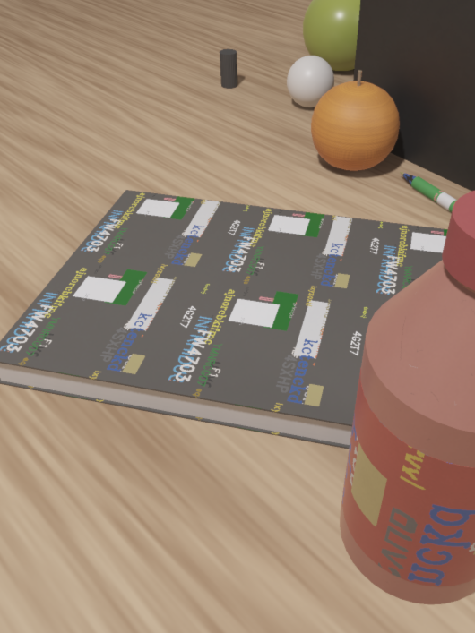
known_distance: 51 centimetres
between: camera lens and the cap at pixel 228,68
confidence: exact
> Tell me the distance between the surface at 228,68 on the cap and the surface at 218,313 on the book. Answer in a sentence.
It comes to 31.4 centimetres.
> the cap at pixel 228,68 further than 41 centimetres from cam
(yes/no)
yes
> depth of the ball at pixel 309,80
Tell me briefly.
Depth: 45.9 centimetres.
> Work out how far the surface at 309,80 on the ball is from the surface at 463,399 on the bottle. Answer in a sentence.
It comes to 38.6 centimetres.
